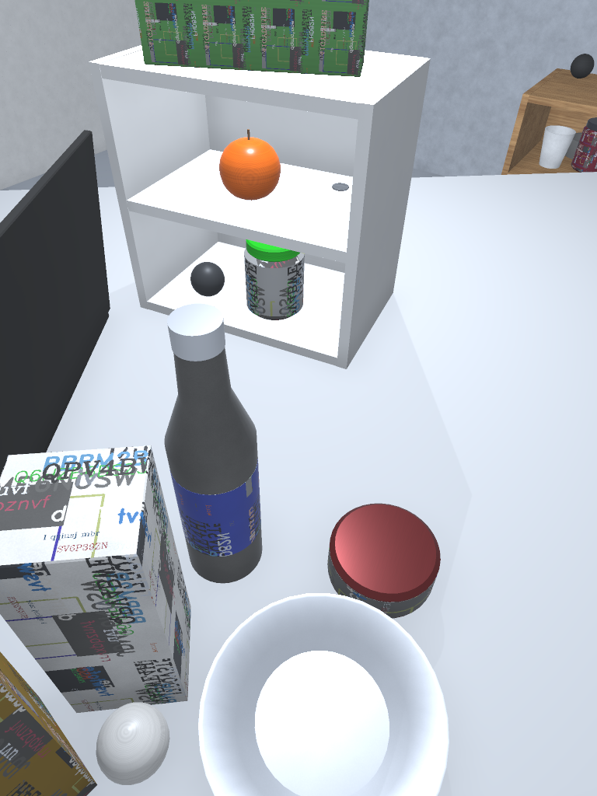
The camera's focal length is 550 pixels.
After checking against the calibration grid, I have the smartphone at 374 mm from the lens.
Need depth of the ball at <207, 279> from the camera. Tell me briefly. 676 mm.
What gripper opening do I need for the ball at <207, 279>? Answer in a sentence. I'd say 41 mm.
